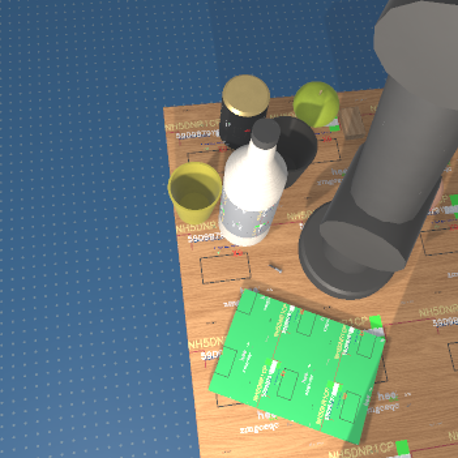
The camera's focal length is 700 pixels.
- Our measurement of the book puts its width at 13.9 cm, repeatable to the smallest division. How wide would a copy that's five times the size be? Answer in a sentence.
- It works out to 69.5 cm.
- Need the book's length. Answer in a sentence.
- It's 20.4 cm long.
